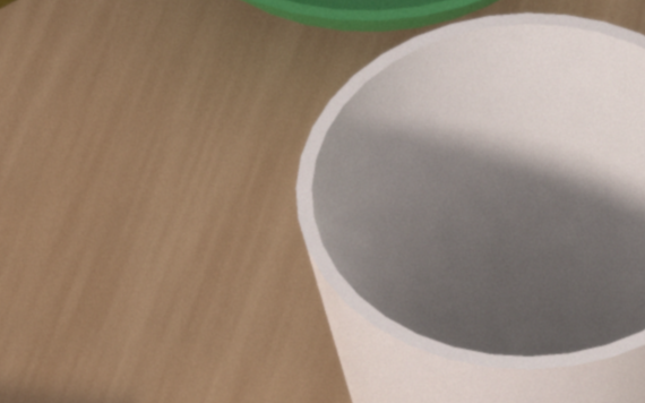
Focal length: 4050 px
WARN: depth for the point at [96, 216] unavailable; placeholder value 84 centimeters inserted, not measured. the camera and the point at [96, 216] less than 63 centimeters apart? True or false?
False
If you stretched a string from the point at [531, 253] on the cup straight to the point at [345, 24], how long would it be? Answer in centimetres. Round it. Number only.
9
